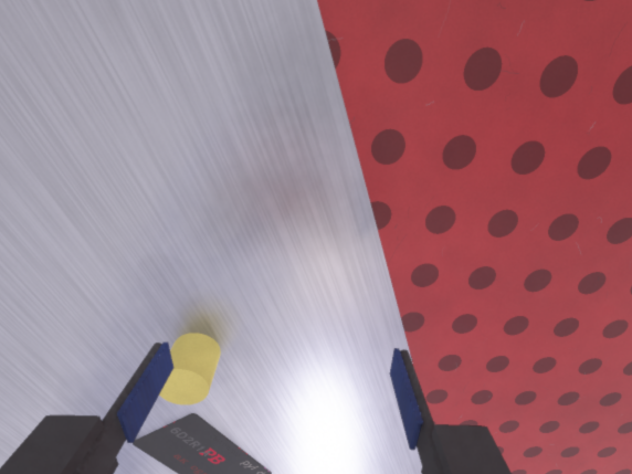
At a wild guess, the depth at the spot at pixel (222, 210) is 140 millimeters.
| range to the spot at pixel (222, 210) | 132 millimeters |
